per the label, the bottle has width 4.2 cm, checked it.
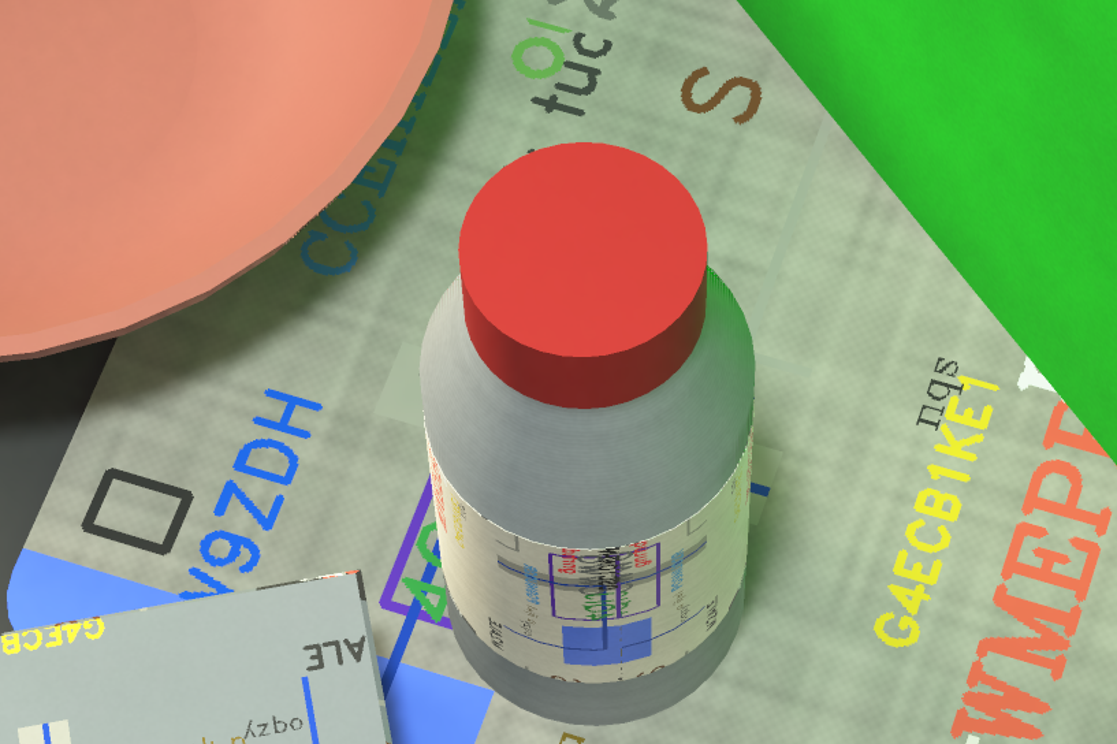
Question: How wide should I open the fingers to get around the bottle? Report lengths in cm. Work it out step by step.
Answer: True size = 4.2 cm (your figure)
There's nothing to calculate: the width is 4.2 cm.
